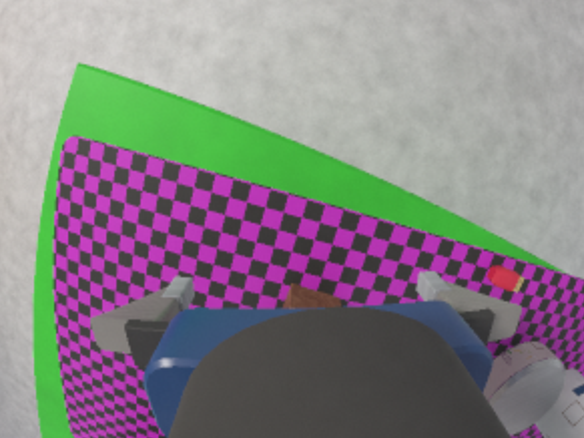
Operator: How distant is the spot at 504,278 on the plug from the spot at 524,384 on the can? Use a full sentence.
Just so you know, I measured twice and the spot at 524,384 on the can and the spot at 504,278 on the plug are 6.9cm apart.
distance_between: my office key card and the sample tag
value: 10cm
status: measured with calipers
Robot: The 3D distance between the spot at 524,384 on the can and the spot at 504,278 on the plug comes to 6.9cm.
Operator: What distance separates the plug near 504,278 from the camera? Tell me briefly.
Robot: Measured from the camera, the plug near 504,278 is 15cm away.
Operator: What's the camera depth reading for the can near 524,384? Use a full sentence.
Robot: Along the camera's viewing axis, the can near 524,384 is 14.8cm out.
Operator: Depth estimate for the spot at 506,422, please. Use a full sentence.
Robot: The distance from the camera to the spot at 506,422 is 15.6cm.
